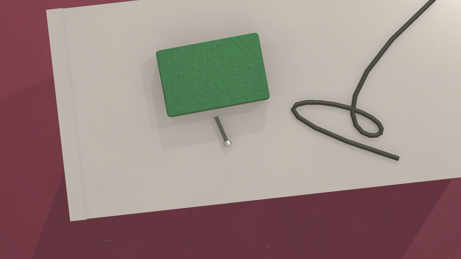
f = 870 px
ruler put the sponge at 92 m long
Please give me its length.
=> That 92 m doesn't fit this picture. I'd estimate 92mm.
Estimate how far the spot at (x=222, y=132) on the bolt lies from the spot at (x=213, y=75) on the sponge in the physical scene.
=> Roughly 55mm.
